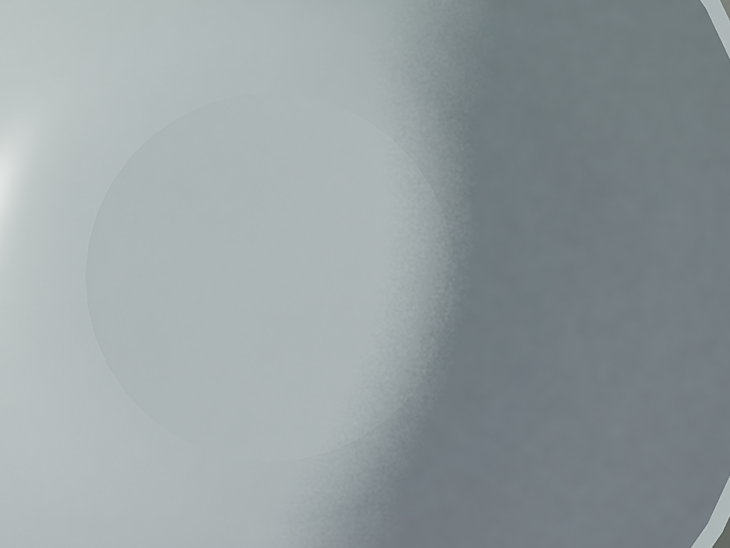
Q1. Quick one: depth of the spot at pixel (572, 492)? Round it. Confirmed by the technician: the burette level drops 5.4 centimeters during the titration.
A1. approx. 29 centimeters

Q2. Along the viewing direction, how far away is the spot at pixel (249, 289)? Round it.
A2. approx. 31 centimeters

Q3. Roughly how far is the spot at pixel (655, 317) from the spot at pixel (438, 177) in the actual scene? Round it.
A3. approx. 6 centimeters

